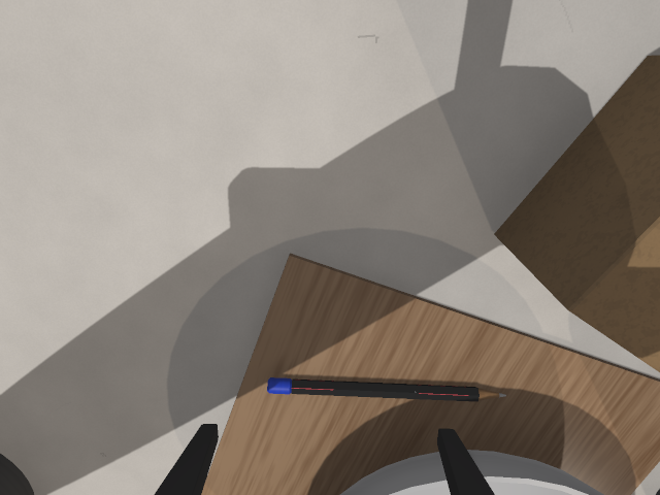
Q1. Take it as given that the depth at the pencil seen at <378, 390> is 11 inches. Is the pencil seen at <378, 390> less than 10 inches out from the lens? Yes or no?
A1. no

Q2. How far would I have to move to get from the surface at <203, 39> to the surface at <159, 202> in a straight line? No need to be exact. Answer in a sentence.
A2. The Euclidean distance from the surface at <203, 39> to the surface at <159, 202> measures 3 inches.

